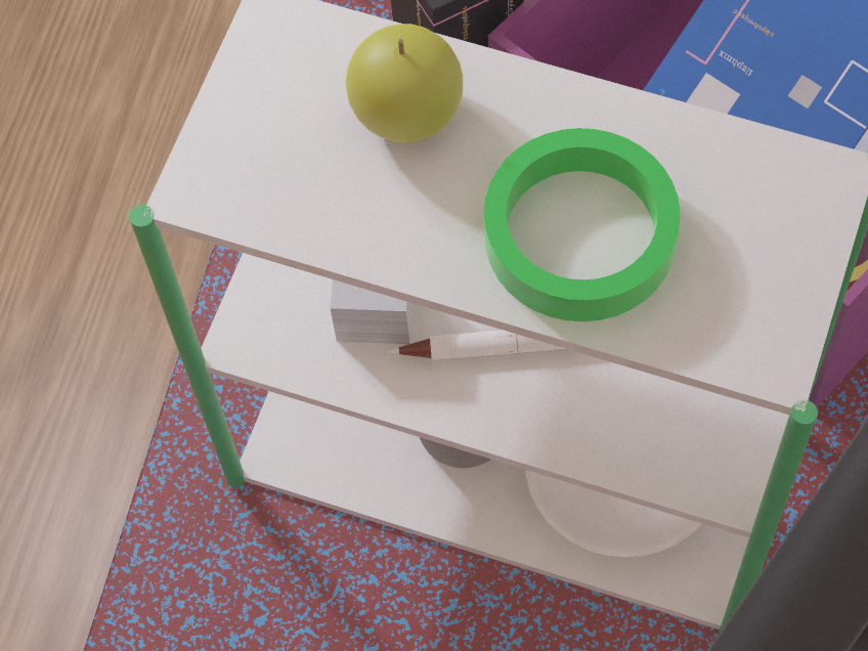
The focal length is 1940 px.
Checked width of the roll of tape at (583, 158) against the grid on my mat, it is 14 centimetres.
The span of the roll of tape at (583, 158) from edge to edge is 14 centimetres.
